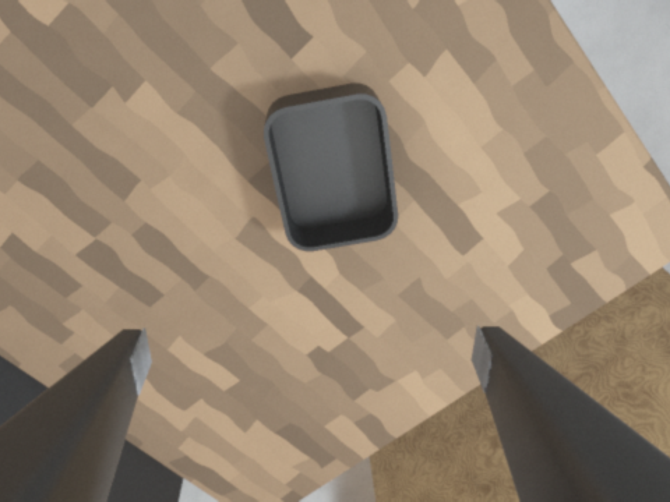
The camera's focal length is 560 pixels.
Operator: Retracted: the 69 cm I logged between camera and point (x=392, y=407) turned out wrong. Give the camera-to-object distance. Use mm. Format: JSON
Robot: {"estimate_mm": 535}
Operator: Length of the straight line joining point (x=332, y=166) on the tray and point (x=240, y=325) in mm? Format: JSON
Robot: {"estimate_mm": 163}
